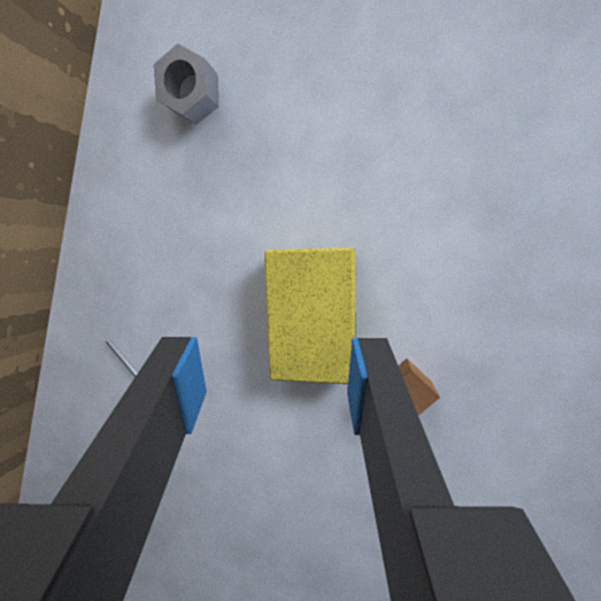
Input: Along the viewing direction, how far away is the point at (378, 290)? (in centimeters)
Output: ~24.2 cm
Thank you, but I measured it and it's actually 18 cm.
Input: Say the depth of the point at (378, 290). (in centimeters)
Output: 18 cm
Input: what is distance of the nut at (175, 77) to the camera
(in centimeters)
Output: ~17.7 cm
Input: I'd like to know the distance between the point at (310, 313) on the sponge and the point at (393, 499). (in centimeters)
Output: ~12.2 cm
